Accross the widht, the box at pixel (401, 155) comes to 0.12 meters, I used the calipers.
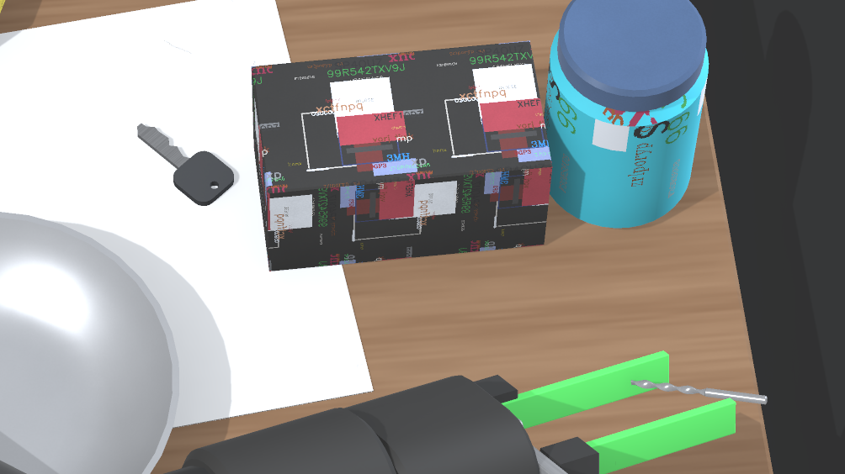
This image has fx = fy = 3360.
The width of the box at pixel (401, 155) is 0.12 meters.
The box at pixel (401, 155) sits 1.38 meters from the camera.
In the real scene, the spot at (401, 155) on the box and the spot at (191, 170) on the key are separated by 0.11 meters, point to point.
